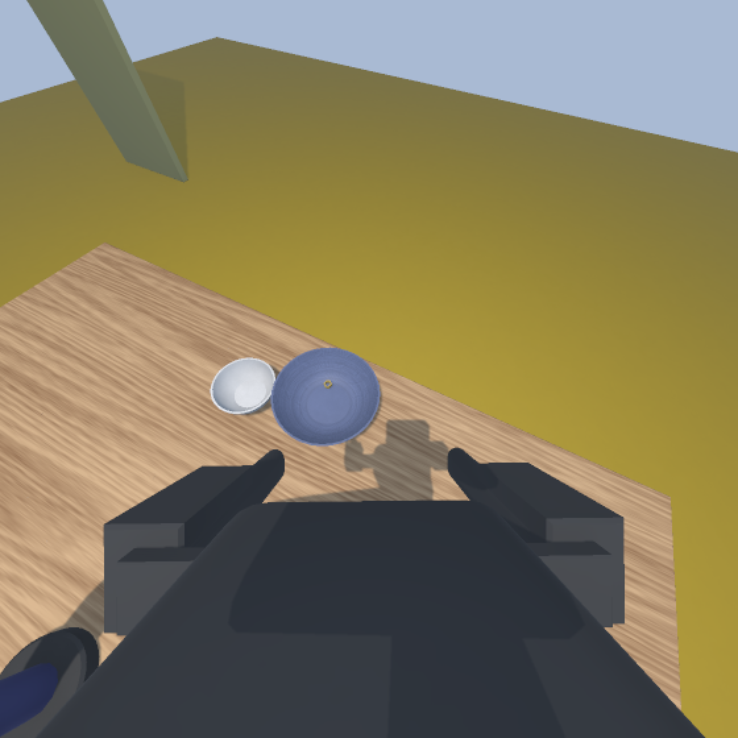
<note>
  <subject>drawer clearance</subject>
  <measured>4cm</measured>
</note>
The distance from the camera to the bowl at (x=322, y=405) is 47.3cm.
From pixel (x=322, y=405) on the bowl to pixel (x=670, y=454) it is 159.5cm.
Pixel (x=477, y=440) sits 45.7cm from the camera.
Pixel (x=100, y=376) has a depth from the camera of 48.9cm.
